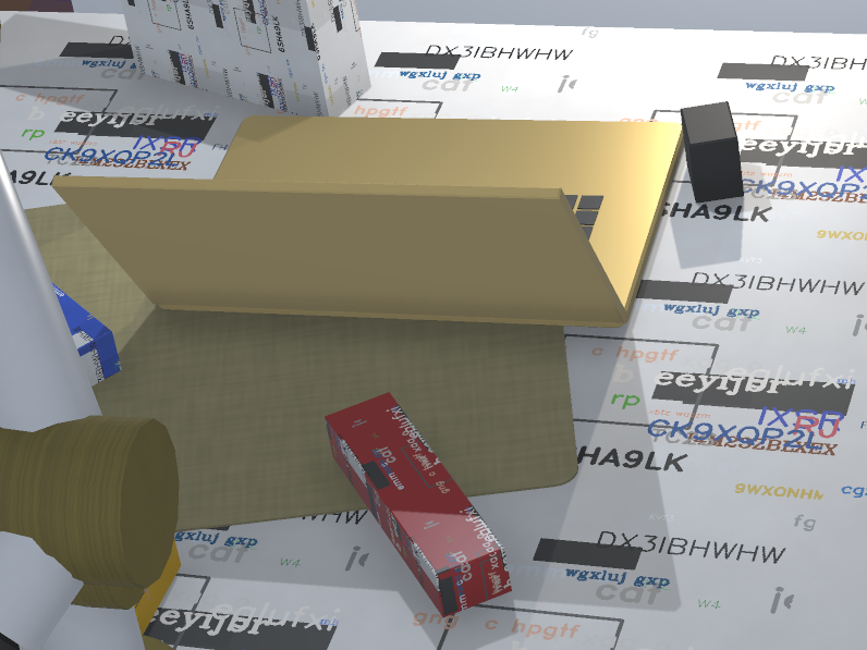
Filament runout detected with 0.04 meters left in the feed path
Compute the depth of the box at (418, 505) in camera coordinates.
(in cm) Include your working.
True size ≈ 5.5 cm
Edges: (382, 527), (453, 479)
Size in the image = √((453 - 382)² + (527 - 479)²) = 86 px
Focal length ≈ 3220 px
Depth = focal length · true size / size in the image = 3220 · 5.5 / 86 = 205.9 cm
